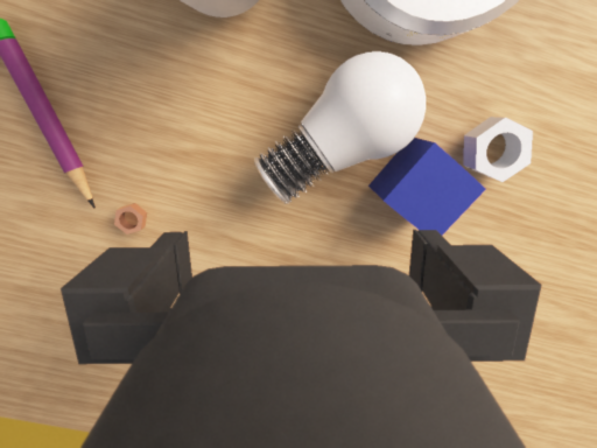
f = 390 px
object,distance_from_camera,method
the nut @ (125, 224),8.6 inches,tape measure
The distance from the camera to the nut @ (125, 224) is 8.6 inches.
